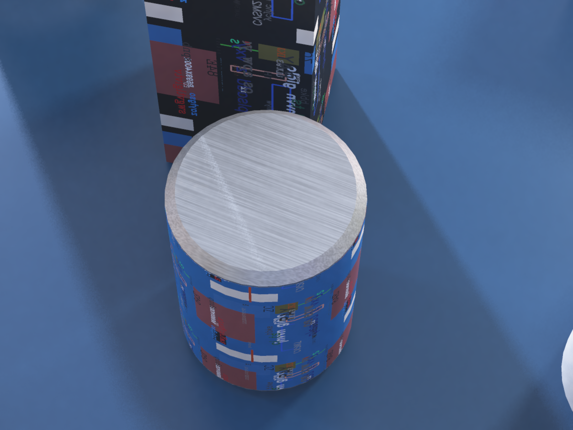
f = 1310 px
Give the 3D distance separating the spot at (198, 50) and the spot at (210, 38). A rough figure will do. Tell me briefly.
Between the spot at (198, 50) and the spot at (210, 38), the distance is 0.01 m.
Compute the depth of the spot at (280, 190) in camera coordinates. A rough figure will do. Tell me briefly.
The z-distance from the camera to the spot at (280, 190) is 0.48 m.
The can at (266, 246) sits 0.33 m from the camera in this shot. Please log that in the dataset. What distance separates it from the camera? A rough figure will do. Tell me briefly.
Relative to the camera, the can at (266, 246) sits at a depth of 0.33 m.
